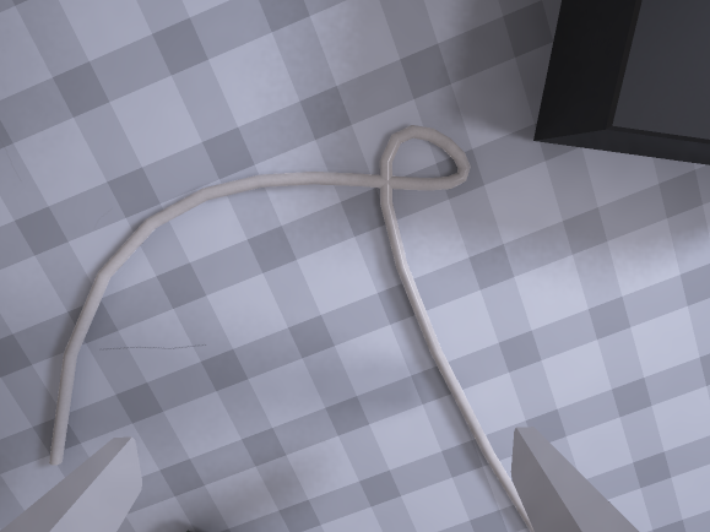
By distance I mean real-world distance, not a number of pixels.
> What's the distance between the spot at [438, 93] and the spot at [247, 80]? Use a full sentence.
The spot at [438, 93] and the spot at [247, 80] are 0.055 m apart.
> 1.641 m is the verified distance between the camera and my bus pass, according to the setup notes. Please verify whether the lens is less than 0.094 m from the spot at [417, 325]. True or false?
false
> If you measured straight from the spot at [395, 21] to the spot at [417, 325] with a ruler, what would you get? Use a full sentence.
From the spot at [395, 21] to the spot at [417, 325] it is 0.09 m.
